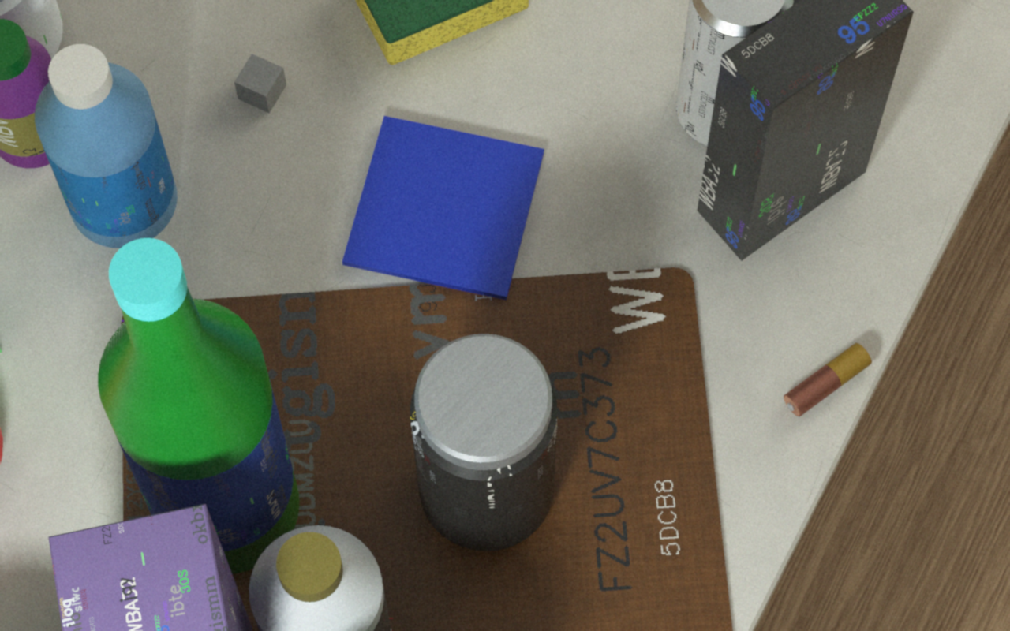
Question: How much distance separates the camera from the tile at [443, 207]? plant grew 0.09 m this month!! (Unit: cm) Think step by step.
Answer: Real span ≈ 9.2 cm
Edge pixels: (363, 189), (525, 224)
Apparent span = √((525 - 363)² + (224 - 189)²) = 166 px
Focal length ≈ 2400 px
Depth = focal length · real span / apparent span = 2400 · 9.2 / 166 = 133.0 cm
